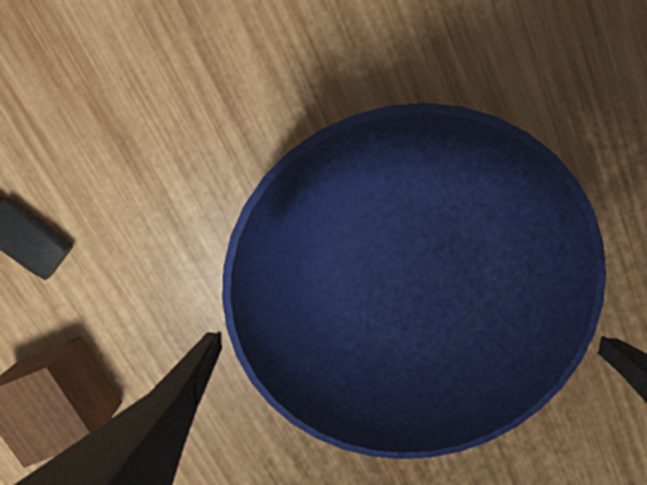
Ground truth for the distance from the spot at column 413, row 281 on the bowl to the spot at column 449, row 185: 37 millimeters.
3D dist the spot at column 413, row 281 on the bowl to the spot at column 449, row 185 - 37 millimeters
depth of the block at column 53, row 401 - 163 millimeters
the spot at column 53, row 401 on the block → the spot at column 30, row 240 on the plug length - 57 millimeters
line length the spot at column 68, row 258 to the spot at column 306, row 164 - 100 millimeters
